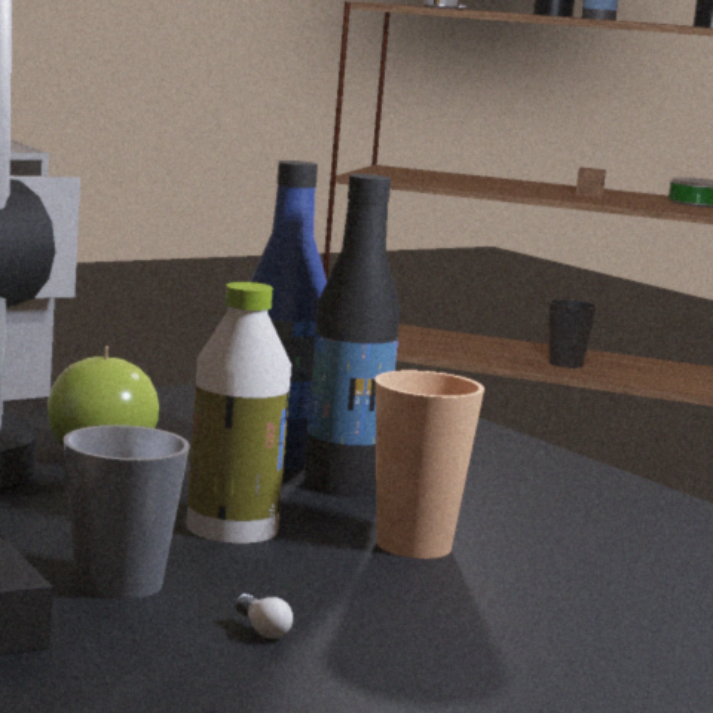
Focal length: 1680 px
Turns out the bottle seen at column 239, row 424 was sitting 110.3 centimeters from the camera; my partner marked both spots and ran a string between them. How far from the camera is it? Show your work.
Depth ~ 110.3 cm (your figure)
Answer: 110.3 cm
